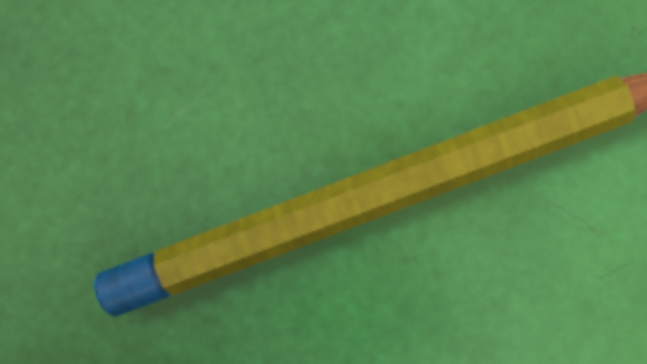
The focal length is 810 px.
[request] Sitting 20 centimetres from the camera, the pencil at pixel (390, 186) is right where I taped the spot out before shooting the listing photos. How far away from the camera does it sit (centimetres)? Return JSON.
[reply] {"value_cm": 20}
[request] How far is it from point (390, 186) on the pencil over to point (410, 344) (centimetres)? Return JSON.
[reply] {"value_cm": 4.5}
